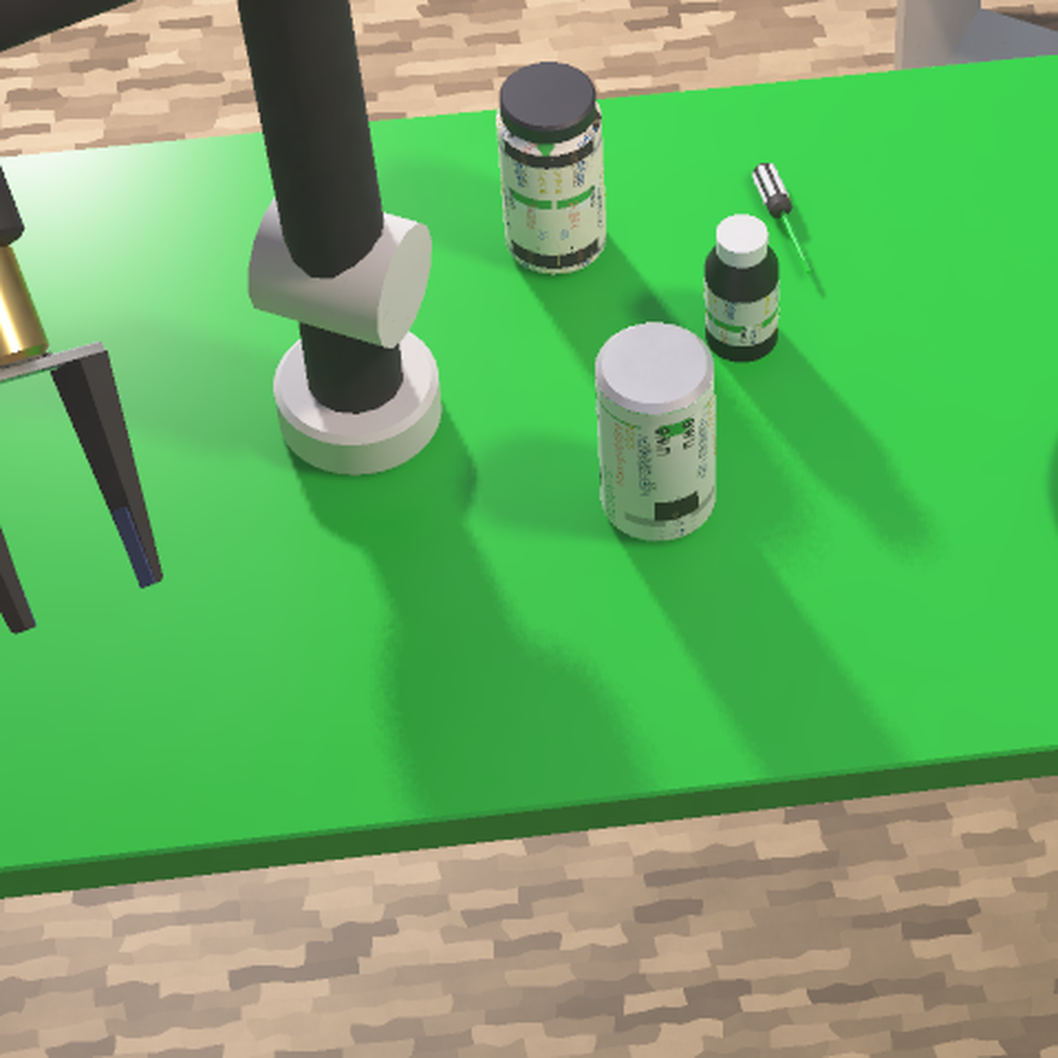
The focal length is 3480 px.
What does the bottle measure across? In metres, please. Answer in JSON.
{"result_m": 0.04}
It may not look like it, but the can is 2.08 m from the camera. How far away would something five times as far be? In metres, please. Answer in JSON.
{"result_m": 10.4}
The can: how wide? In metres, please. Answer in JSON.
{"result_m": 0.07}
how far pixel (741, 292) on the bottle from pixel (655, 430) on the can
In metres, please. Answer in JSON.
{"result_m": 0.16}
